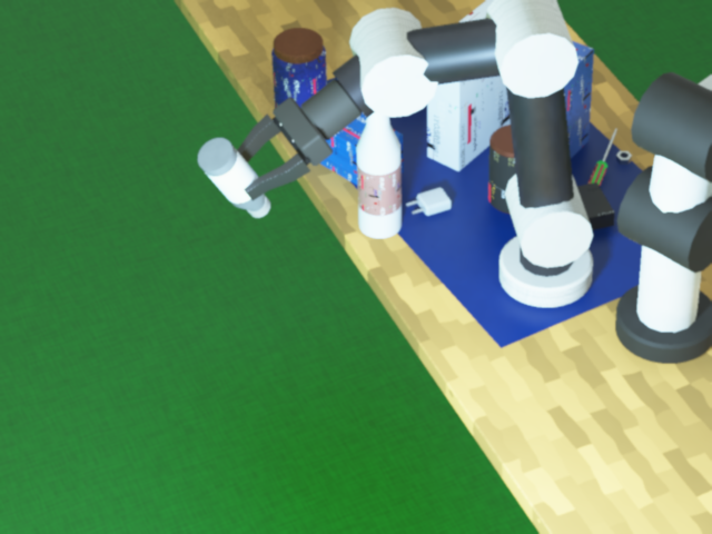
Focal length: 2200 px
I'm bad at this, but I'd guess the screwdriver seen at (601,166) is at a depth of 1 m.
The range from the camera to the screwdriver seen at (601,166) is 3.15 m.
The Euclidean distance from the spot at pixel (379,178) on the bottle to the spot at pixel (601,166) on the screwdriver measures 0.35 m.
